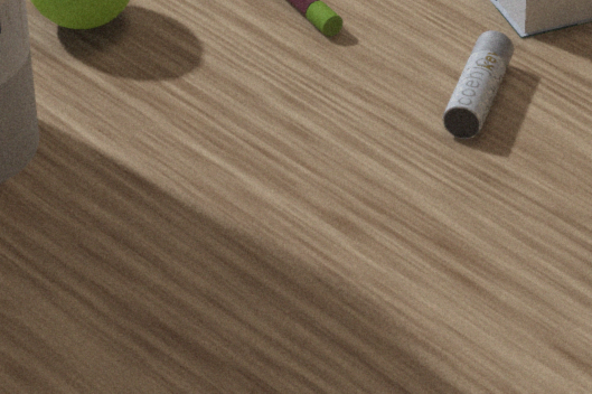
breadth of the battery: 14mm
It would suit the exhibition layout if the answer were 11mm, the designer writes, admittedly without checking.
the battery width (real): 14mm
